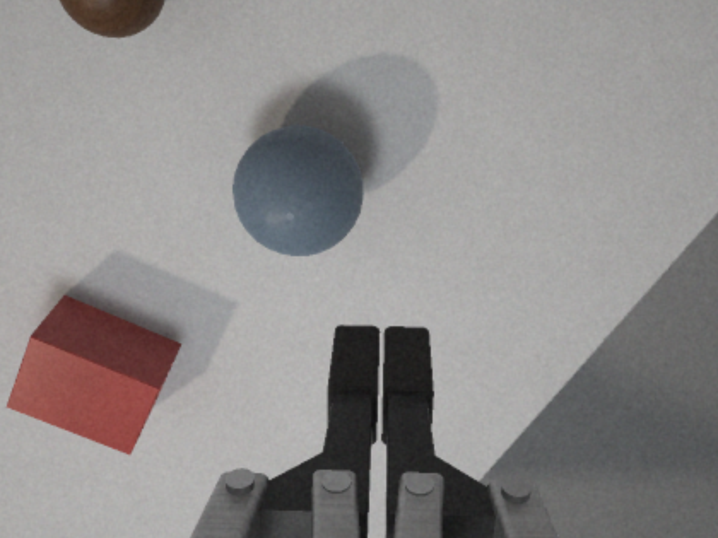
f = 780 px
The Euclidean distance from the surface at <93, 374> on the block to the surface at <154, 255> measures 0.064 meters.
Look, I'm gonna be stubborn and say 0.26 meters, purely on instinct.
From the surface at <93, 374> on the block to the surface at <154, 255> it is 0.064 meters.
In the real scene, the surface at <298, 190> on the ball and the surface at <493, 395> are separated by 0.173 meters, point to point.
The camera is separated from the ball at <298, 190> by 0.313 meters.
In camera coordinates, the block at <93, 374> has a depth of 0.374 meters.
